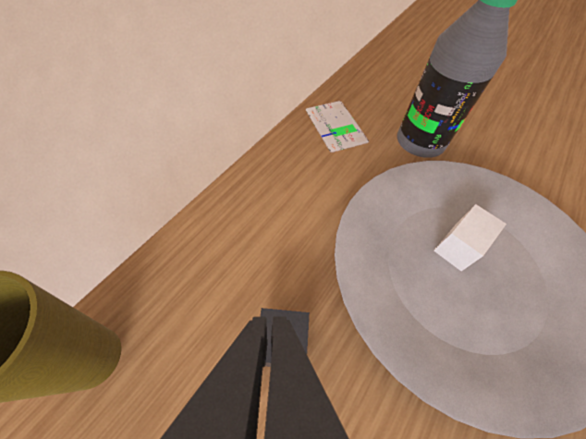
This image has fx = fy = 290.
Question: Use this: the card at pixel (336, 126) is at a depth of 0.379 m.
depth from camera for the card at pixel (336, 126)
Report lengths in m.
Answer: That's given as 0.379 m.

